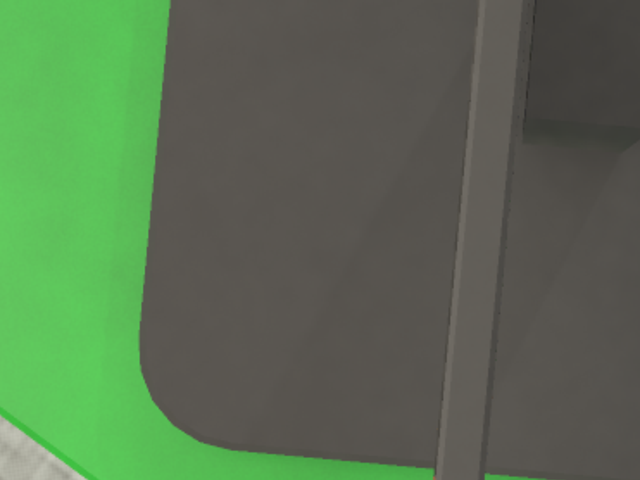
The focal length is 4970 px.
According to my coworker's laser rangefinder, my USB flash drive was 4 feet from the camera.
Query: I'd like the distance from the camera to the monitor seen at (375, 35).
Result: 4.1 feet
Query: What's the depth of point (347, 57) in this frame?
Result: 4.1 feet
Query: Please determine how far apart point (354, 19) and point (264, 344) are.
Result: 0.3 feet
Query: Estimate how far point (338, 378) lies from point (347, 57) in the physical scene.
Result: 0.3 feet
